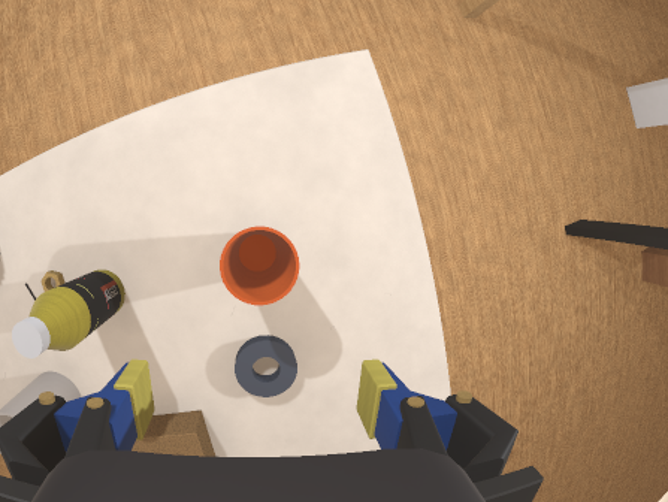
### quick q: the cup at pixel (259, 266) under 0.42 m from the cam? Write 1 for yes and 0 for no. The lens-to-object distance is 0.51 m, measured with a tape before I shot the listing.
0

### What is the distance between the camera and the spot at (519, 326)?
1.983 m

